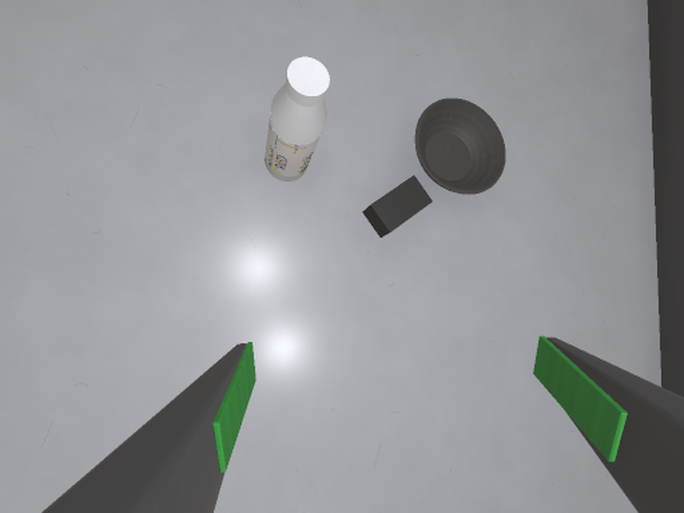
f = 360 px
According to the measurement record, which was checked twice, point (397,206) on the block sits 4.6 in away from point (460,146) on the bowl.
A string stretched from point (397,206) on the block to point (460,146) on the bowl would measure 4.6 in.
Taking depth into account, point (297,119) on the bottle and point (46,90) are 8.8 in apart.
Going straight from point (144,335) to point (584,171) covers 19.4 in.
